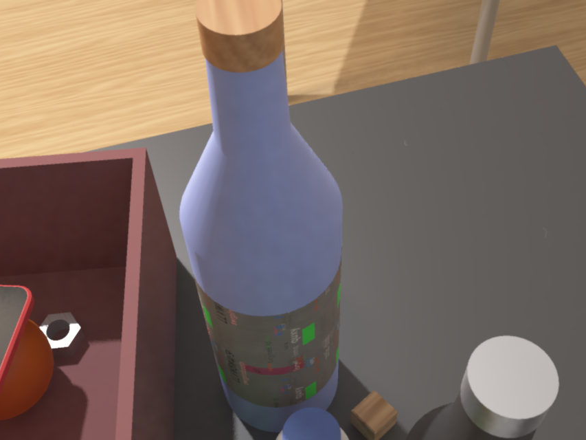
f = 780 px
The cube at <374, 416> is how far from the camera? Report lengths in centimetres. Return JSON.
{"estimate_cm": 47.2}
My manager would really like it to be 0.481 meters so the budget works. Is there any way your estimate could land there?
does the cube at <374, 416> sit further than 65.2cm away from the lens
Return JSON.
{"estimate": false}
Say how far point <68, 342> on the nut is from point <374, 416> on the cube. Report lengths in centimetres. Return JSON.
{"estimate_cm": 20.5}
